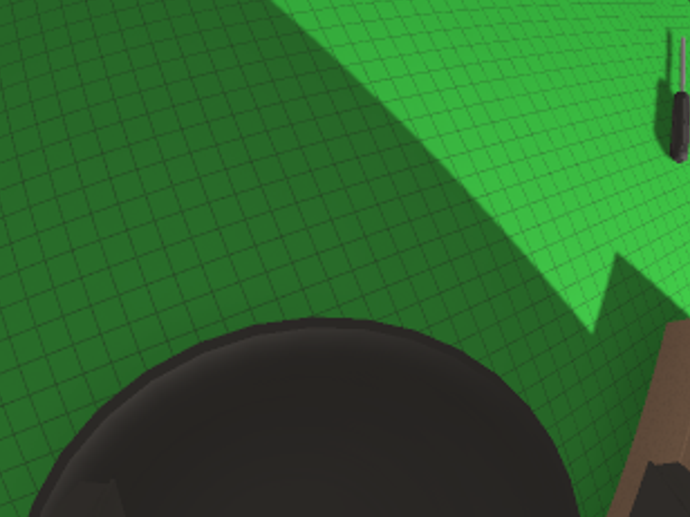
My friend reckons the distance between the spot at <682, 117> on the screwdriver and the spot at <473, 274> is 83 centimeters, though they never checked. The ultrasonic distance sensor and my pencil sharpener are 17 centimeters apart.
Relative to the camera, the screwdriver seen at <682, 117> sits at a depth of 30 centimeters.
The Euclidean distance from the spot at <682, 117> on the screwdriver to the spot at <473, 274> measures 20 centimeters.
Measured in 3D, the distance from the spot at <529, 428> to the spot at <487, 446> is 2 centimeters.
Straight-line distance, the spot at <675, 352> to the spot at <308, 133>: 21 centimeters.
